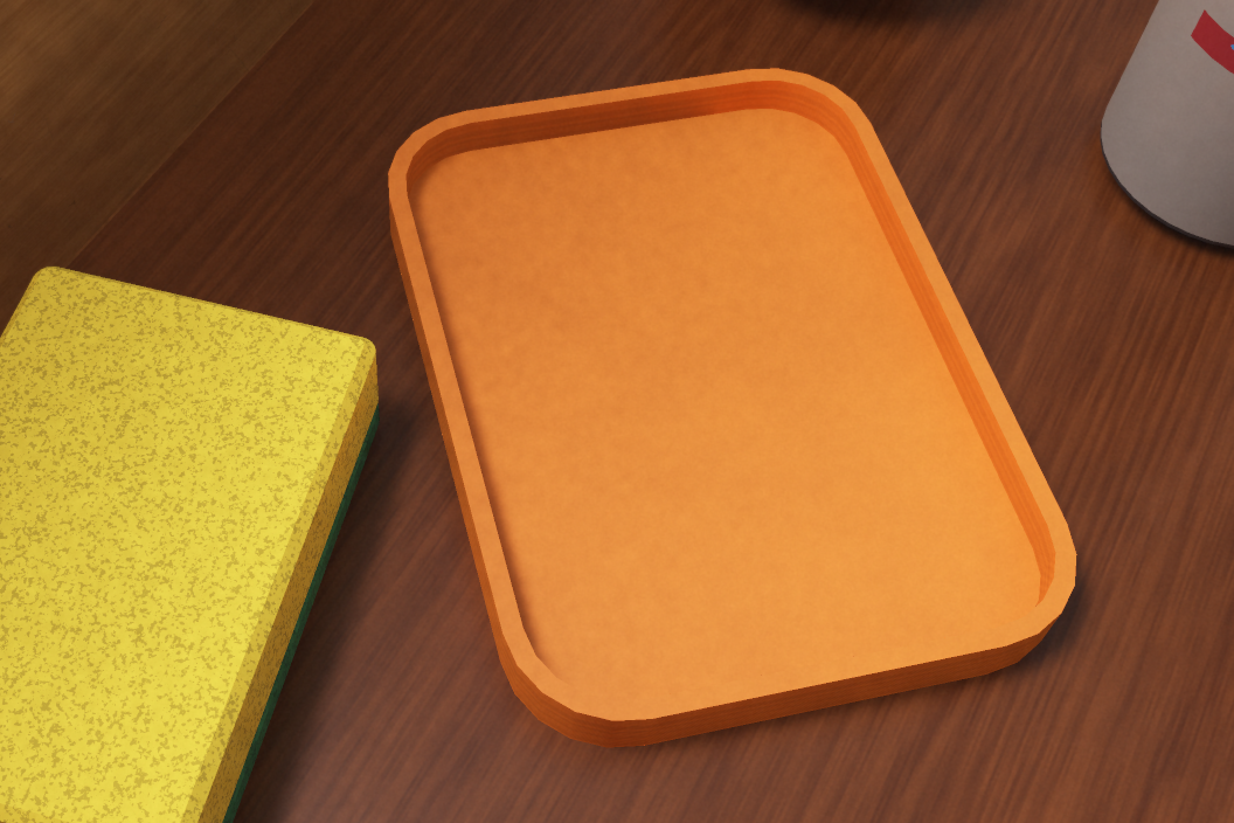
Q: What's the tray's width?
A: 10 centimeters
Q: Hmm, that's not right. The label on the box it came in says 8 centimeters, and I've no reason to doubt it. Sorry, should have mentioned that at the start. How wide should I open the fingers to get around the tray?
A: 8 centimeters
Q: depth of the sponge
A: 19 centimeters
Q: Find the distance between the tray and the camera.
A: 23 centimeters
